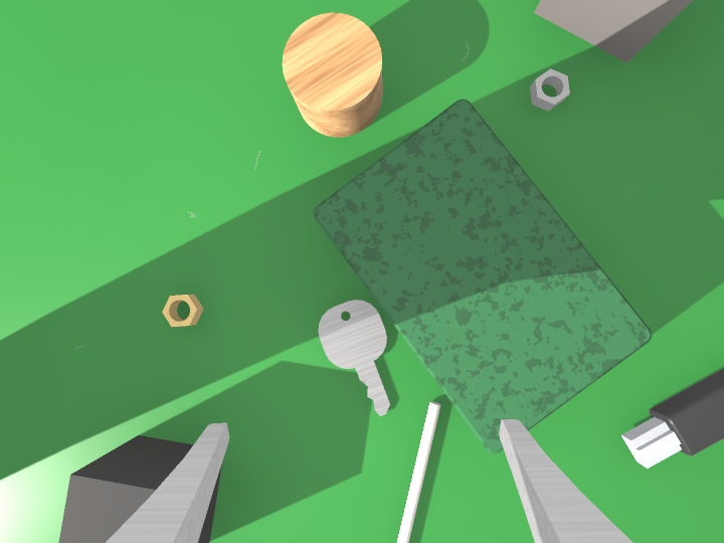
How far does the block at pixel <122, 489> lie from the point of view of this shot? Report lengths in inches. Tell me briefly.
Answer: Close to 5.6in.
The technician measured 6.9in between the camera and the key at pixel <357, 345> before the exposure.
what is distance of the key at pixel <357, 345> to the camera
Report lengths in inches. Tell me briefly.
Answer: 6.9in from the camera.
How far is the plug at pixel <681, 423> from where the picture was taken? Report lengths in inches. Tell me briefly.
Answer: It's 6.2in away.
